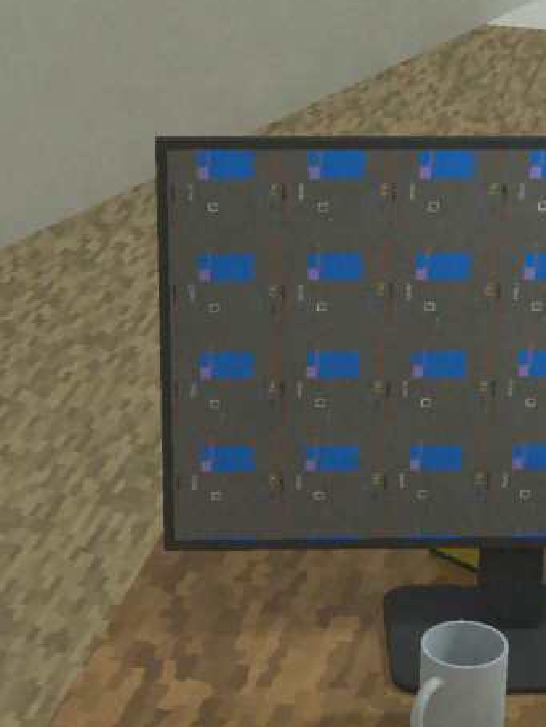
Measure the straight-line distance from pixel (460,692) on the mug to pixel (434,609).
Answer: About 23cm
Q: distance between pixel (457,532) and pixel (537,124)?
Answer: About 396cm
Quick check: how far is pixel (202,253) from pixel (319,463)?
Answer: About 22cm
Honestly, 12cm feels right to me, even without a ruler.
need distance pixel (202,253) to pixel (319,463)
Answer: About 22cm
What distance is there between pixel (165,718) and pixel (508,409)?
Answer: About 39cm
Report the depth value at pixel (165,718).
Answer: About 202cm
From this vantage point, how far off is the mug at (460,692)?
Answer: About 193cm
